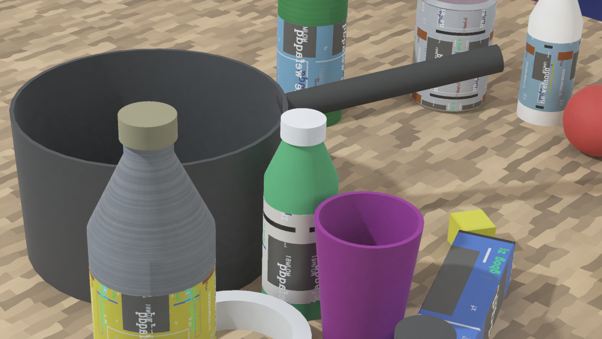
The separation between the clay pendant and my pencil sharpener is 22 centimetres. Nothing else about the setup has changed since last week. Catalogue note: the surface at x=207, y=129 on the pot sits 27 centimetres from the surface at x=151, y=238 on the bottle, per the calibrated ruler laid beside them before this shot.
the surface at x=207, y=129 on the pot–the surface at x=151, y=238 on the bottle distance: 27 centimetres
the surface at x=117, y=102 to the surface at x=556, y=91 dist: 30 centimetres
